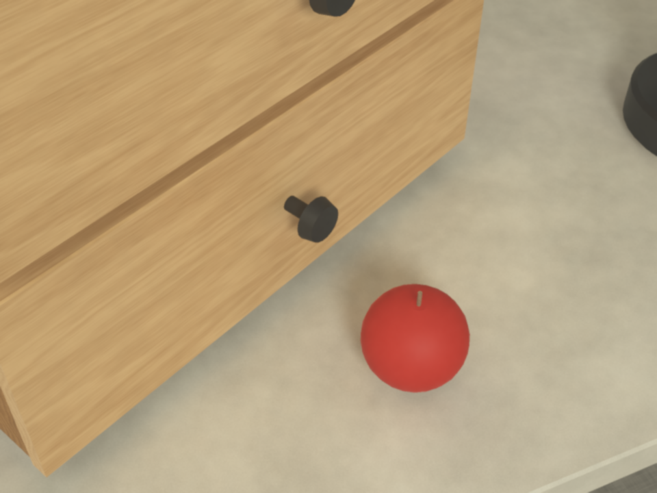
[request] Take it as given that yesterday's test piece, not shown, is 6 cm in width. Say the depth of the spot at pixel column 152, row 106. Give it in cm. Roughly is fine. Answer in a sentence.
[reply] The camera sees the spot at pixel column 152, row 106 at a depth of 40 cm.
